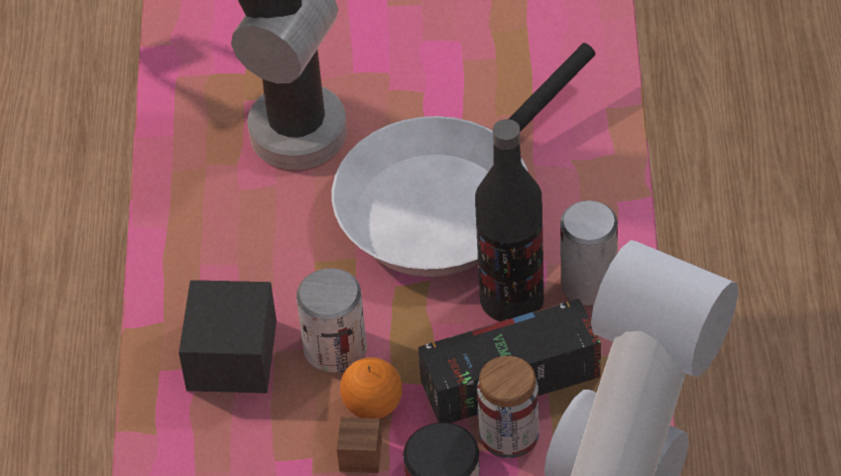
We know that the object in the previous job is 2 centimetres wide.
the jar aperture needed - 7 centimetres.
